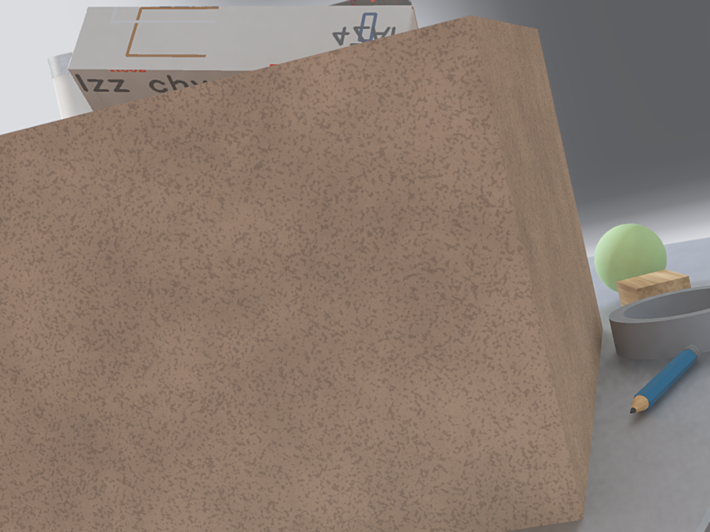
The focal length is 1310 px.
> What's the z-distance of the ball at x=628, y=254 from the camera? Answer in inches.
40.5
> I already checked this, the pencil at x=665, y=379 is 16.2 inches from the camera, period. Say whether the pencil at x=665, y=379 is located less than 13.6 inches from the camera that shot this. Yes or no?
no
